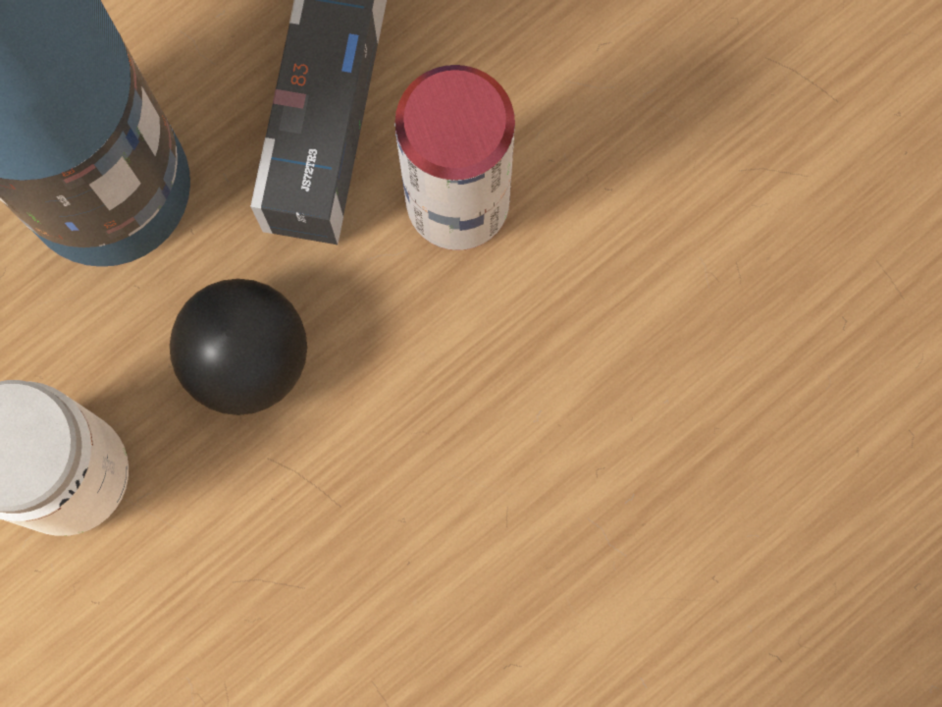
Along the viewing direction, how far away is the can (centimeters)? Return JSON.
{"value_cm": 73.9}
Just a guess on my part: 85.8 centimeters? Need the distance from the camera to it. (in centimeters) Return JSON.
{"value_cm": 73.9}
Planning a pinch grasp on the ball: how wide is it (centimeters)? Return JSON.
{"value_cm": 6.5}
